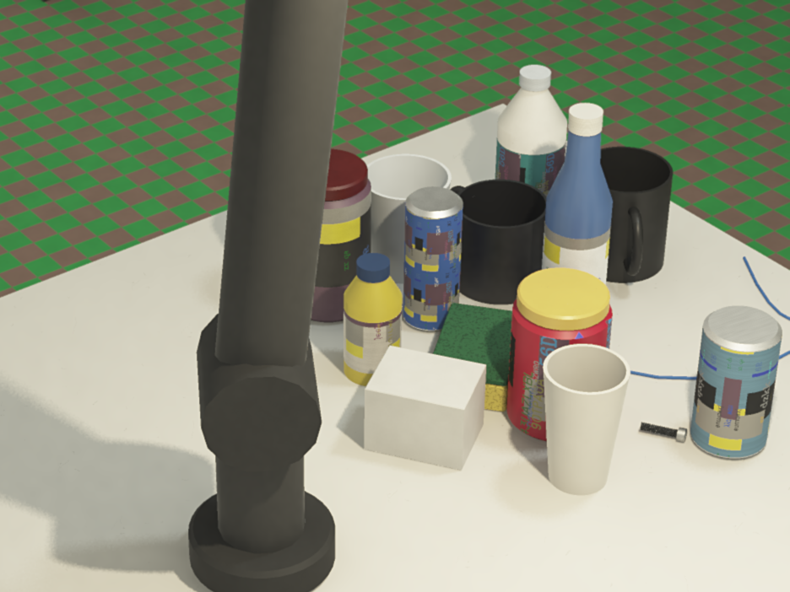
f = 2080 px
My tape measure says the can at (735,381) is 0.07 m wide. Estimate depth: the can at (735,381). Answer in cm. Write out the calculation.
True size ≈ 7.0 cm (given)
Opposite edges: (696, 377), (774, 387)
Apparent size = √((774 − 696)² + (387 − 377)²) = 79 px
Distance = focal length × true size ÷ apparent size = 2080 × 7.0 ÷ 79 = 184.3 cm
